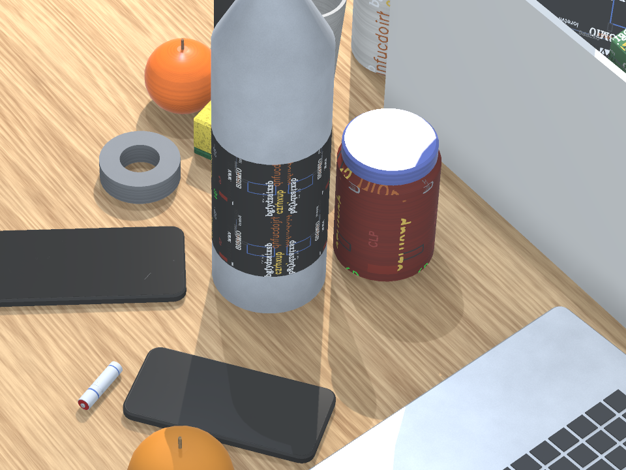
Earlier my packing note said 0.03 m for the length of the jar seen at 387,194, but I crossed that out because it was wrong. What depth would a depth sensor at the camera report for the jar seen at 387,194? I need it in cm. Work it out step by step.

Real size ≈ 13.4 cm
Edge pixels: (383, 281), (391, 108)
Size in pixels = sqrt((391 - 383)^2 + (281 - 108)^2) = 173 px
Focal length ≈ 2410 px
Distance = focal length * real size / size in pixels = 2410 * 13.4 / 173 = 186.7 cm
